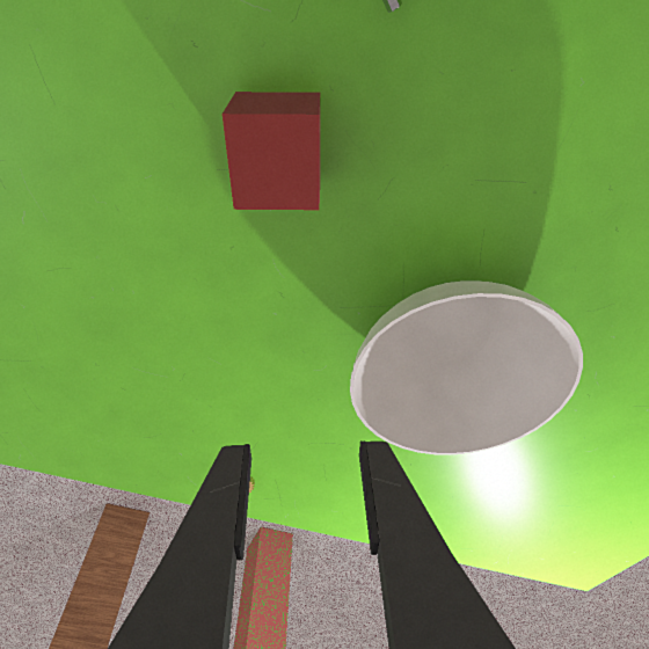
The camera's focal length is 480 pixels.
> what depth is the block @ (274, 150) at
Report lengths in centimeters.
30cm or so.
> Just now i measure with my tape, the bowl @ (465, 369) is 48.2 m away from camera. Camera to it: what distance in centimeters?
That 48.2 m doesn't fit this picture. I'd estimate 48.2cm.
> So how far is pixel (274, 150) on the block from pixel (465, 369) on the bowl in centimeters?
About 29.3cm.
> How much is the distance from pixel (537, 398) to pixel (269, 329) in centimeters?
Straight line: 25.8cm.
